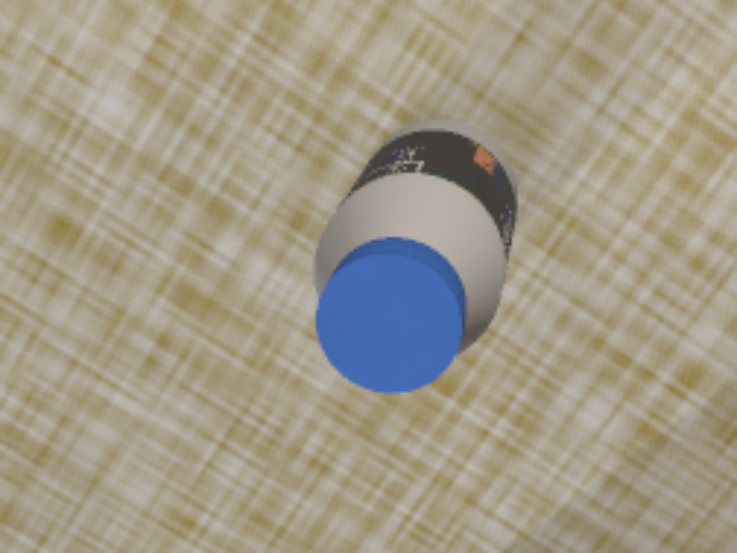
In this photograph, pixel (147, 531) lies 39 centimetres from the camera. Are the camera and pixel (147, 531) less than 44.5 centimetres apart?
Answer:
Yep
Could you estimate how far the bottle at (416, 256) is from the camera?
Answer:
Depth: 25.8 centimetres.
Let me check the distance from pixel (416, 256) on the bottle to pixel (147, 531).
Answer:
It comes to 16.4 centimetres.
